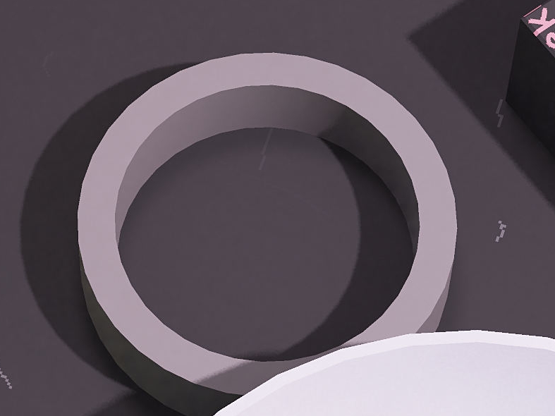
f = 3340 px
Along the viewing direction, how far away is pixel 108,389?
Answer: around 83.6 cm
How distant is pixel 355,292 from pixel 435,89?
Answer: around 6.2 cm
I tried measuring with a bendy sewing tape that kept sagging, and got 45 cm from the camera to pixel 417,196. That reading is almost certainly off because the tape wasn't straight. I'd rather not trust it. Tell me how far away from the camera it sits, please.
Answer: around 83.4 cm
